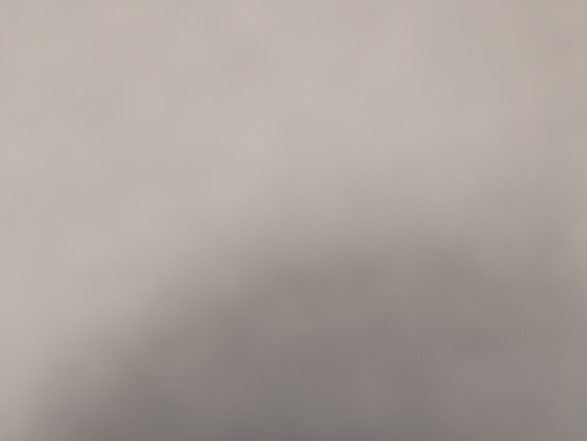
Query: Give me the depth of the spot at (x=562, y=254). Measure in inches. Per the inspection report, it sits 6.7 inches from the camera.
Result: No need to estimate: it's 6.7 inches.
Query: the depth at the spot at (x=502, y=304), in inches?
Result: Depth: 6.7 inches.
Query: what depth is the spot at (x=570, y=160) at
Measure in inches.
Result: 6.5 inches from the camera.
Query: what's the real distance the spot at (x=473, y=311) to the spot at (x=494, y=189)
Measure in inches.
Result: I get 0.7 inches.
